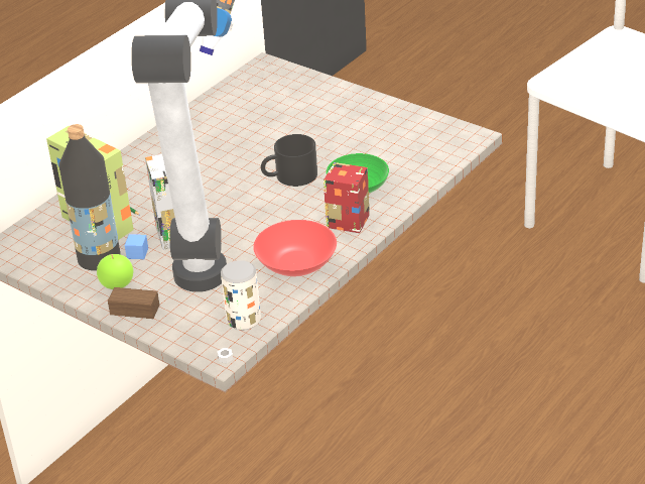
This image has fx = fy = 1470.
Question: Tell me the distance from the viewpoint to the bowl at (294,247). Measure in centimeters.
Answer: 297cm

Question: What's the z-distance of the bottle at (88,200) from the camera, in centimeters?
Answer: 285cm

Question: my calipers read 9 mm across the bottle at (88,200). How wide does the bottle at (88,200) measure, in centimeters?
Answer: It looks closer to 9cm, so I'd double-check that 9 mm.

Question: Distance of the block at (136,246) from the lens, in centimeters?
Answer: 295cm

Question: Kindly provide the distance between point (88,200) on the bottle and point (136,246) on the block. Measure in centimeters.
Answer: 16cm

